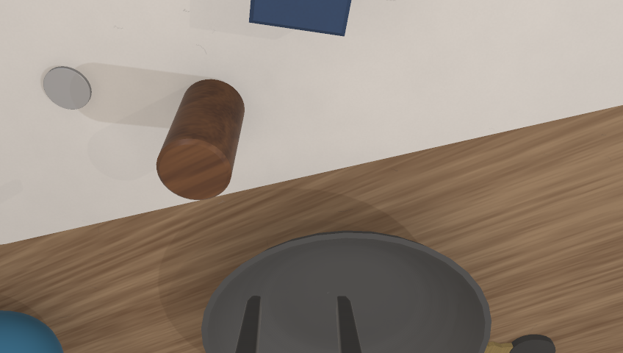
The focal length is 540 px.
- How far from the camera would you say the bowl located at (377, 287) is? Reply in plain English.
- Around 0.283 metres.
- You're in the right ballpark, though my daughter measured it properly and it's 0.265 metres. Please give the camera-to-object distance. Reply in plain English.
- Depth: 0.265 metres.
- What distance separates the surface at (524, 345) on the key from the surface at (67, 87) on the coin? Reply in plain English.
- Straight line: 0.256 metres.
